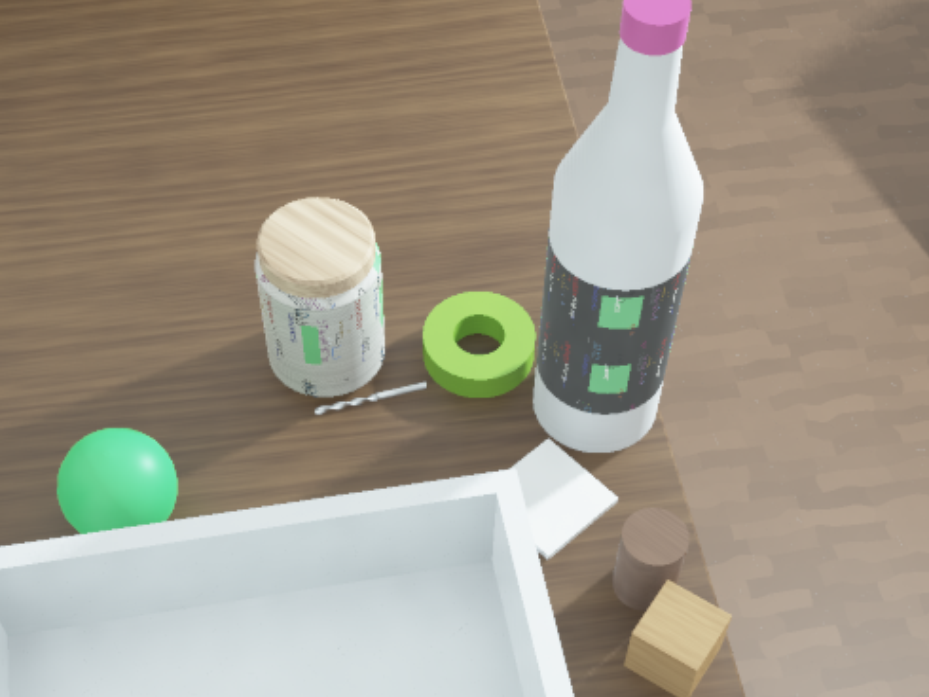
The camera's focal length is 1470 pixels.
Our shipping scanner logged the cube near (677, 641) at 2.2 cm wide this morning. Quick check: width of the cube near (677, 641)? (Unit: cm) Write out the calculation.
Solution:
Real size ≈ 2.2 cm (as stated)
There's nothing to calculate: the width is 2.2 cm.
